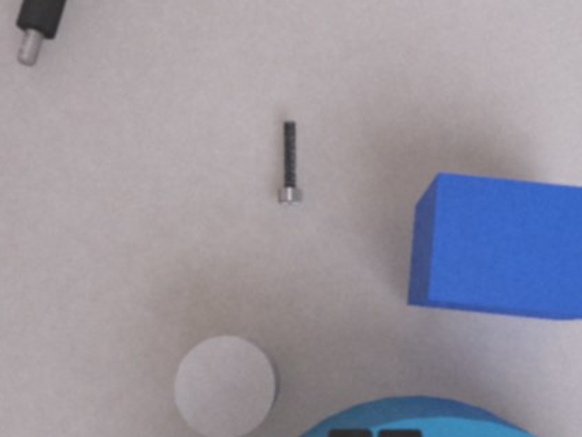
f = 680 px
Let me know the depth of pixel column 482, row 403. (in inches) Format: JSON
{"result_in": 7.7}
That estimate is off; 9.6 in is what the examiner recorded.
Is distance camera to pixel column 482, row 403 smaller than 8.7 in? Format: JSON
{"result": false}
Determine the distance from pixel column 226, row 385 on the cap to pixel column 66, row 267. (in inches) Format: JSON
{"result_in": 3.2}
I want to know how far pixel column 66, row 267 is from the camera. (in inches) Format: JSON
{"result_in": 10.2}
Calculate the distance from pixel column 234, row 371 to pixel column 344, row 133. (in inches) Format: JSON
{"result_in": 3.9}
